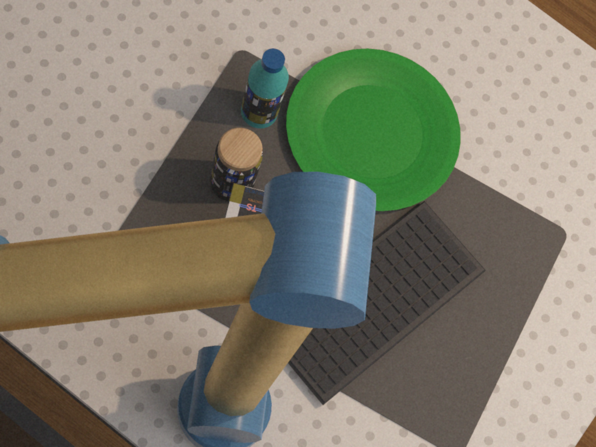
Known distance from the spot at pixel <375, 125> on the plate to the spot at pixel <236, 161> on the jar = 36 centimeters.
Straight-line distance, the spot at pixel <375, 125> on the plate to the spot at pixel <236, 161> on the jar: 36 centimeters.
